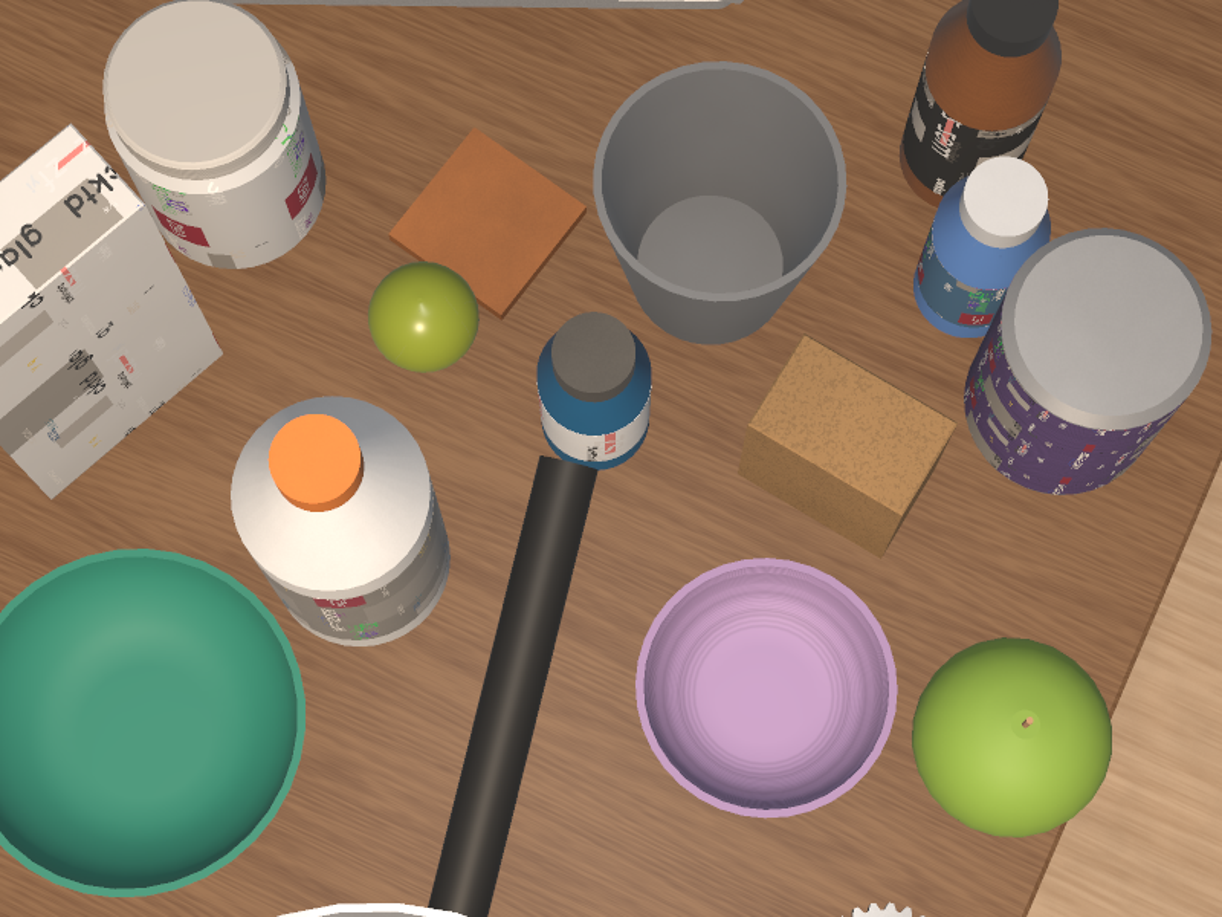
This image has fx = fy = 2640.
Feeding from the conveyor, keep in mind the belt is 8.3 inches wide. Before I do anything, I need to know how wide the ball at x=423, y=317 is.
Approx. 1.6 inches.
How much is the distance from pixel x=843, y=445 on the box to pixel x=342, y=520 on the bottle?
Approx. 7.4 inches.
